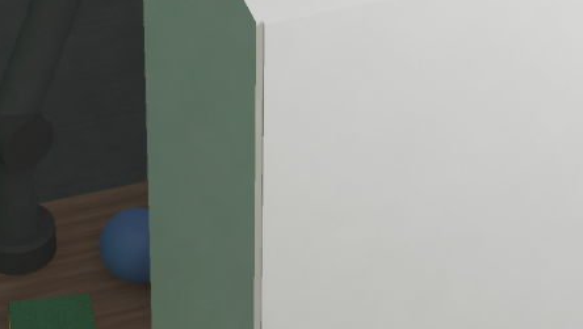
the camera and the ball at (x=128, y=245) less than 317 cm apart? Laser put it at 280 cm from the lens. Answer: yep
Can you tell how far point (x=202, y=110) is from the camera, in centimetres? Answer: about 235 cm
